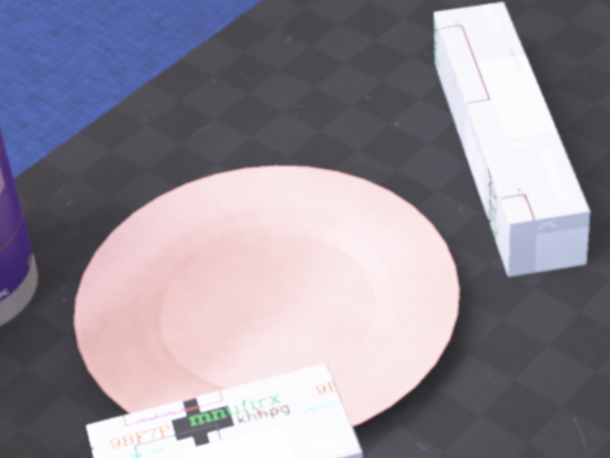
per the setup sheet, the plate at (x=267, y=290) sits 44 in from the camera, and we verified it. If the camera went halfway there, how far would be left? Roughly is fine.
22 in
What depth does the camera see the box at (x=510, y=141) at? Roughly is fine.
around 45 in
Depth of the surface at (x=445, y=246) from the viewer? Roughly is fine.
around 44 in
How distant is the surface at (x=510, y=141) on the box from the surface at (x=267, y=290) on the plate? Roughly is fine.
around 8 in
